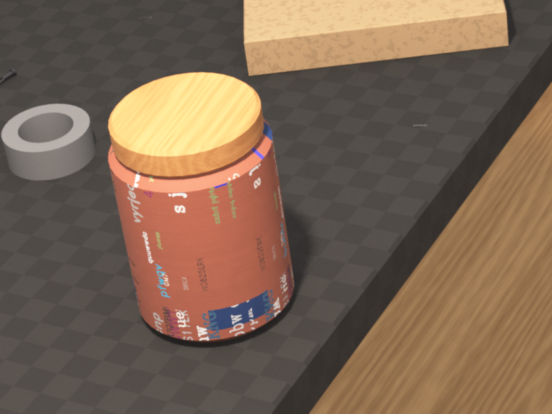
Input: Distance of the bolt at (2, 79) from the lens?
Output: 120.3 centimeters
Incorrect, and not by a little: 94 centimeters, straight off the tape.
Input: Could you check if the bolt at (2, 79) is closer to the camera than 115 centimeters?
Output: yes
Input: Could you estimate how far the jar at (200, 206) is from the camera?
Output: 71.4 centimeters
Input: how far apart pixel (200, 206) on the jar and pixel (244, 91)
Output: 4.9 centimeters
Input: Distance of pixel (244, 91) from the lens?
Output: 73.3 centimeters
